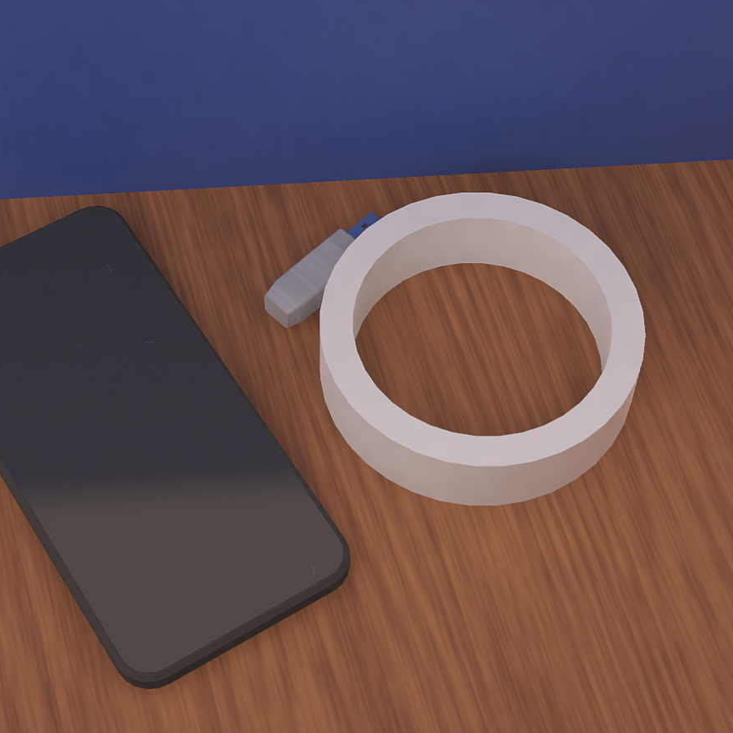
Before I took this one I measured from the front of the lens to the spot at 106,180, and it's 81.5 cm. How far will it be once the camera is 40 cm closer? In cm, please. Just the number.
41.5
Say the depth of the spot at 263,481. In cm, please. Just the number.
73.8
